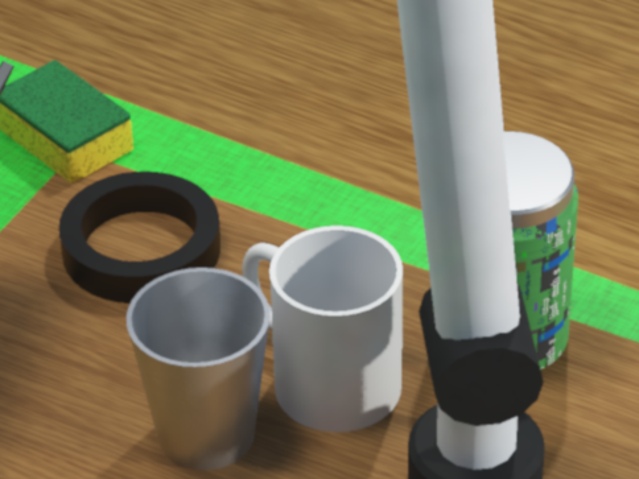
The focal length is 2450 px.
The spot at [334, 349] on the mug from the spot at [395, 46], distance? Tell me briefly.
Around 173 cm, point to point.
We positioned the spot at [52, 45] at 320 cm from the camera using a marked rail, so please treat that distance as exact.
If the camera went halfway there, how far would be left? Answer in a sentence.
Going by the figure you gave, it's 160 cm.
